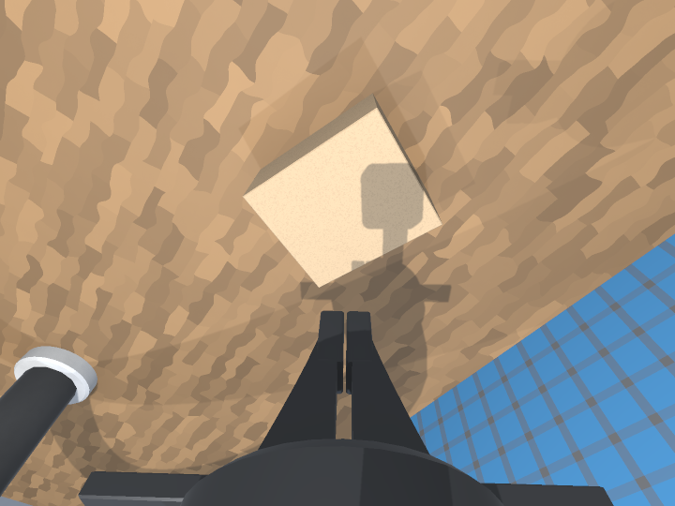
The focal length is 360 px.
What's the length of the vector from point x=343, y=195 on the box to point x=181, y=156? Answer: 15.5 cm
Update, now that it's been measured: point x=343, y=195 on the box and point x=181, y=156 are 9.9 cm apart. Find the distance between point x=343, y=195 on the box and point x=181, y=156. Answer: 9.9 cm
